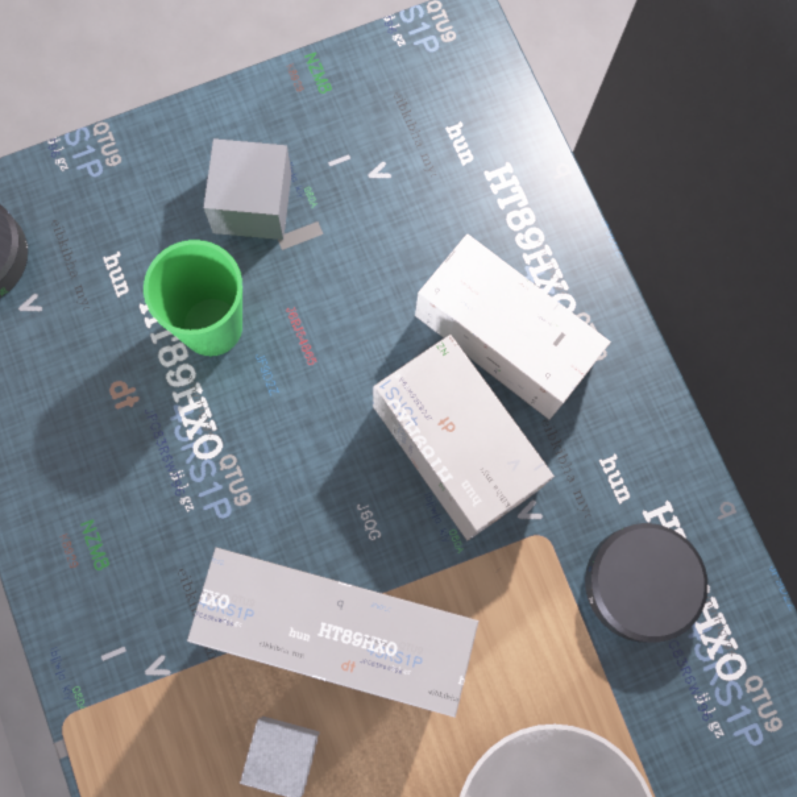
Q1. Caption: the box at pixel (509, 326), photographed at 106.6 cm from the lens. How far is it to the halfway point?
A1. 53.3 cm

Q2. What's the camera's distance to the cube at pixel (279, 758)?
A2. 99.5 cm

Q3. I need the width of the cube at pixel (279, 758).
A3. 5.3 cm

